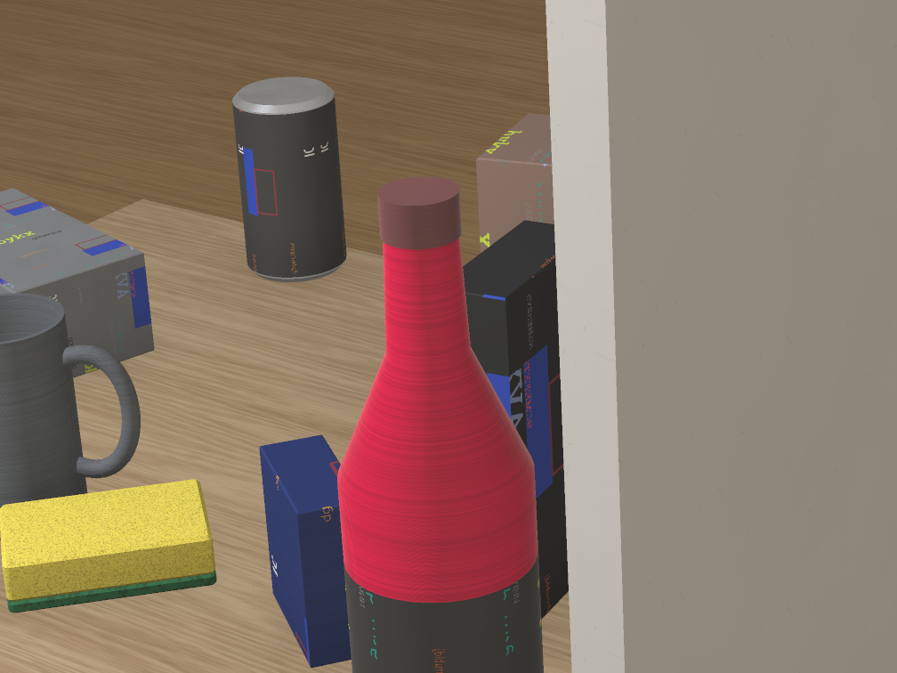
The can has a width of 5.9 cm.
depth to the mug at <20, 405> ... 116.3 cm
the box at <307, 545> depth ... 104.5 cm
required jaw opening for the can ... 5.9 cm
